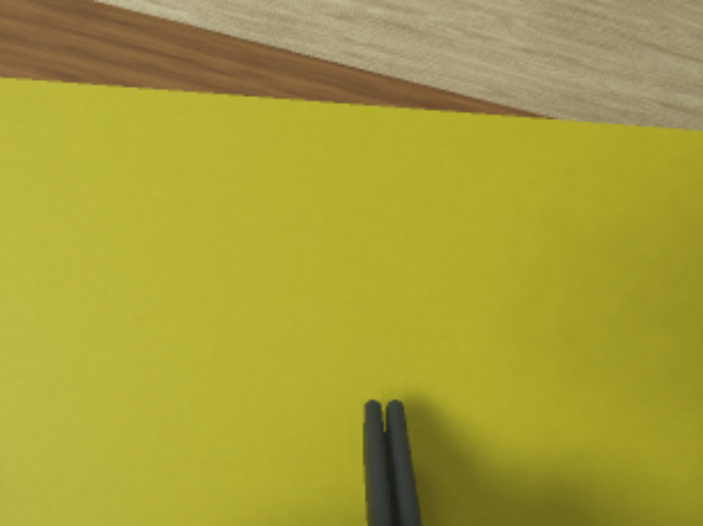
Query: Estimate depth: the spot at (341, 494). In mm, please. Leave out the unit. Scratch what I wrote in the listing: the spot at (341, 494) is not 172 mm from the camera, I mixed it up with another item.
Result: 160
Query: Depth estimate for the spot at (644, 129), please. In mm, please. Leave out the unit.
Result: 180
